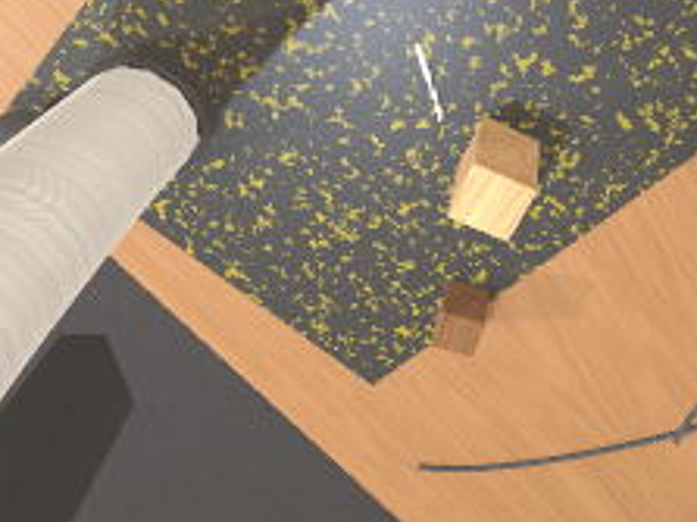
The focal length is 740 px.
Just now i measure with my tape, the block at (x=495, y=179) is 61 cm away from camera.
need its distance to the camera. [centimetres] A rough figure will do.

61 cm.

